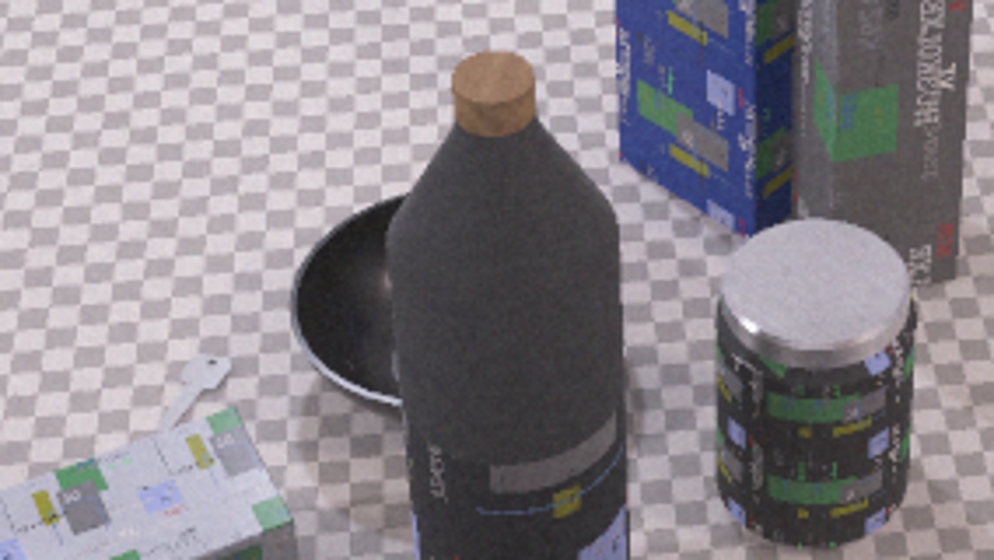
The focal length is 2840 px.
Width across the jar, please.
Roughly 84 mm.
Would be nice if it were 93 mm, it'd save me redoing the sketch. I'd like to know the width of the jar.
I'd say 84 mm.
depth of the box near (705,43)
I'd estimate 1368 mm.
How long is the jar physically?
Approximately 143 mm.
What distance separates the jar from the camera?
The camera is 1192 mm from the jar.
